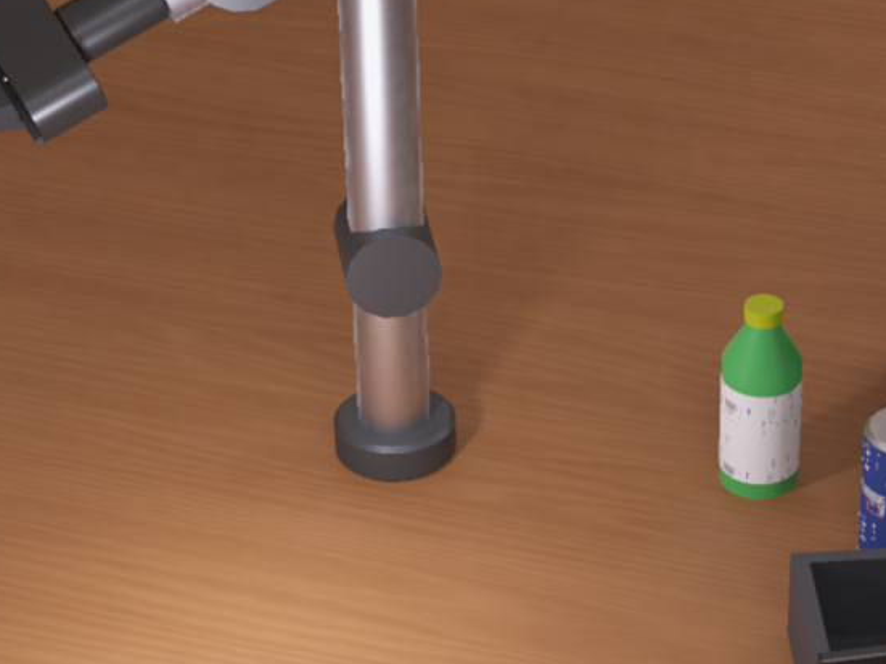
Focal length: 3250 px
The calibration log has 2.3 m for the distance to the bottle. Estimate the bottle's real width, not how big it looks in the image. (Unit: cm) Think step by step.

Distance ≈ 230.0 cm, as given
Edges: (720, 395), (799, 397)
Apparent size = √((799 - 720)² + (397 - 395)²) = 79 px
Physical size = distance · apparent size / focal length = 230.0 · 79 / 3250 = 5.6 cm
